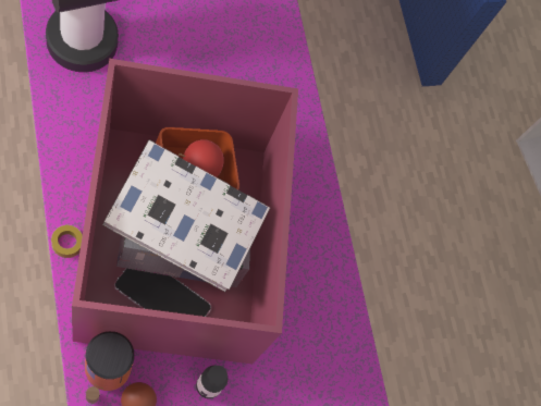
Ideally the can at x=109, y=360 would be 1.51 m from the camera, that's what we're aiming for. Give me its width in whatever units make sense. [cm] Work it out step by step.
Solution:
Distance from the camera ≈ 129.4 cm
Edge pixels: (85, 360), (133, 360)
Apparent span = 133 − 85 = 48 px
Focal length ≈ 860 px
Real span = distance from the camera × apparent span / focal length = 129.4 × 48 / 860 = 7.2 cm
